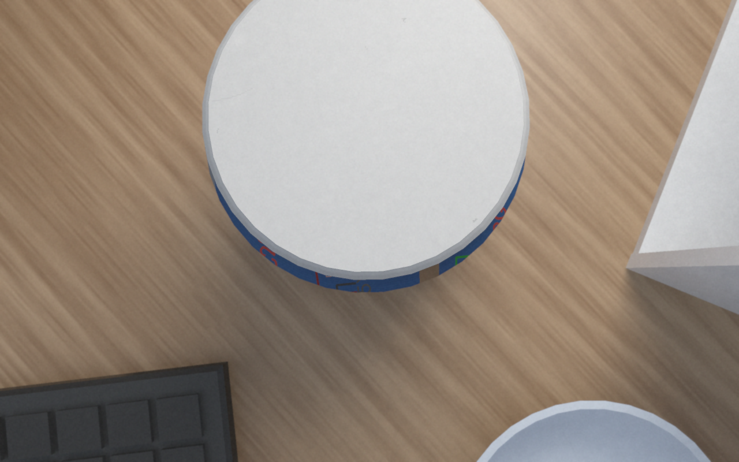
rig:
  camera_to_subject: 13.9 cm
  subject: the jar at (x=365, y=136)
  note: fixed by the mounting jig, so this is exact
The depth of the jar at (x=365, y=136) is 13.9 cm.
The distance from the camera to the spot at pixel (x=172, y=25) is 23.4 cm.
